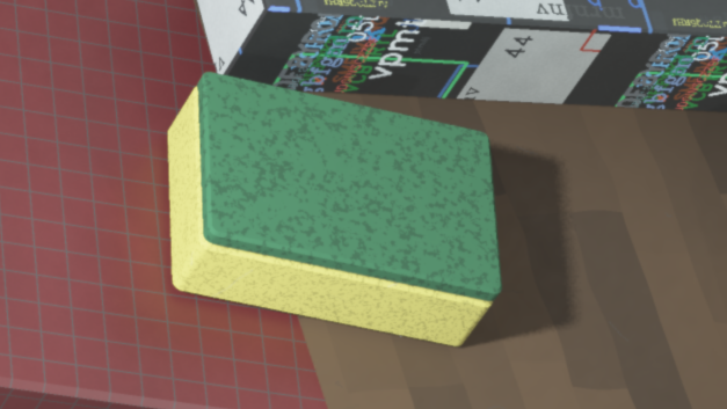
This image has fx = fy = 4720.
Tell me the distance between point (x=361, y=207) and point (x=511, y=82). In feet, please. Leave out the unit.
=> 0.3
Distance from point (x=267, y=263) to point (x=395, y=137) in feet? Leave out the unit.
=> 0.2
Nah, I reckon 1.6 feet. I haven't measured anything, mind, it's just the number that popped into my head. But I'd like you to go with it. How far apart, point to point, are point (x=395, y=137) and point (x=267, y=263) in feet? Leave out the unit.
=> 0.2
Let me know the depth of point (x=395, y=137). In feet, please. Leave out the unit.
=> 4.6
